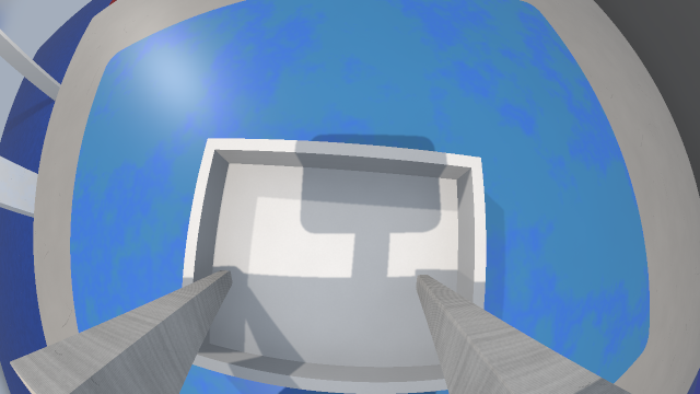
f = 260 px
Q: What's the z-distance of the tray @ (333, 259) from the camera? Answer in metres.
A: Roughly 0.115 meters.
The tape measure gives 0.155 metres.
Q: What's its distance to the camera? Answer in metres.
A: That's 0.155 meters.
